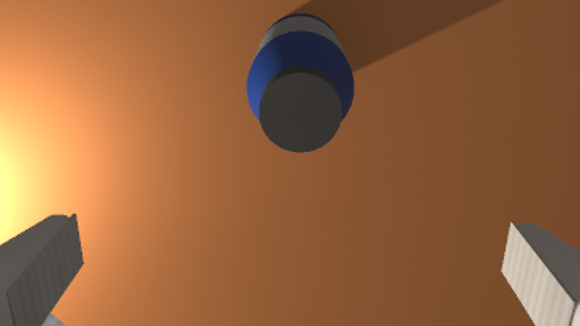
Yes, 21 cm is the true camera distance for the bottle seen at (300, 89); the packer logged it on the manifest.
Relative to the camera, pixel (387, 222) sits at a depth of 38 cm.
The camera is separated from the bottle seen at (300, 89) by 21 cm.
